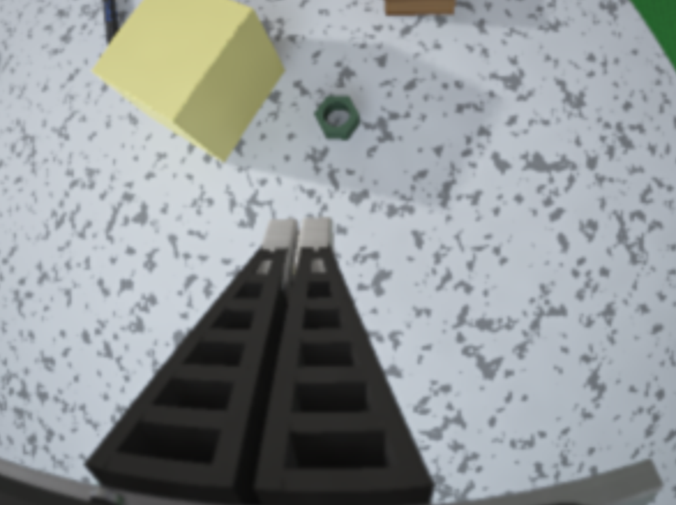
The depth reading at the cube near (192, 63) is 6.7 inches.
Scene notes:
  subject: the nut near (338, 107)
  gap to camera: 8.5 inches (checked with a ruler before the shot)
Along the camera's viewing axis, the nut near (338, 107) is 8.5 inches out.
